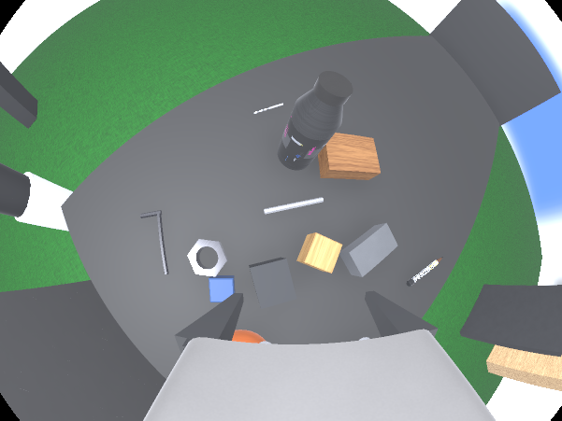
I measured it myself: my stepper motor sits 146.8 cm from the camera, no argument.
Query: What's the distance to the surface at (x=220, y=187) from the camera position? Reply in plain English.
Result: The surface at (x=220, y=187) sits 24.8 cm from the camera.
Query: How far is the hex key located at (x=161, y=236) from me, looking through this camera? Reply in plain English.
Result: Seen from the camera, the hex key located at (x=161, y=236) lies at a depth of 21.9 cm.
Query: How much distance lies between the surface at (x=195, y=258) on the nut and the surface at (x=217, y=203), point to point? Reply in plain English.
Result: The vector from the surface at (x=195, y=258) on the nut to the surface at (x=217, y=203) has a length of 7 cm.
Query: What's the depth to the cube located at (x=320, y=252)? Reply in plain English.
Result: The camera is separated from the cube located at (x=320, y=252) by 22 cm.
